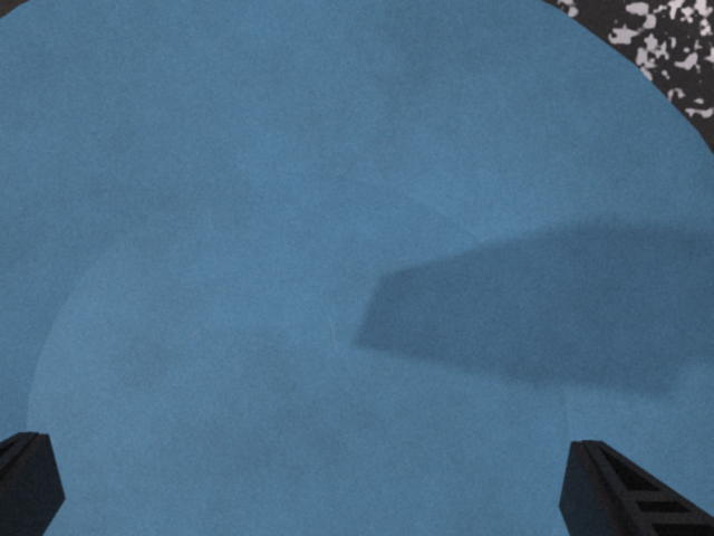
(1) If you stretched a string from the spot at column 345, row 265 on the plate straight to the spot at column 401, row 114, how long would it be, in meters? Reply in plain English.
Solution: Just about 0.04 metres.
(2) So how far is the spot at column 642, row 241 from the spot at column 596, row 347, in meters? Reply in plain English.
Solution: Just about 0.03 metres.
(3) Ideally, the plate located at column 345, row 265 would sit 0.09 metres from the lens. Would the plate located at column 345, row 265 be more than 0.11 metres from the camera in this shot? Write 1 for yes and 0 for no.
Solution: 1
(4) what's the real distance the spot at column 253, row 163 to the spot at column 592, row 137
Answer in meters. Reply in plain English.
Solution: About 0.09 metres.
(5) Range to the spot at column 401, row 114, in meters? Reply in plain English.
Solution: Close to 0.15 metres.
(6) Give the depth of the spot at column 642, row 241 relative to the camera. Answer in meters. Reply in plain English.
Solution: 0.15 metres.
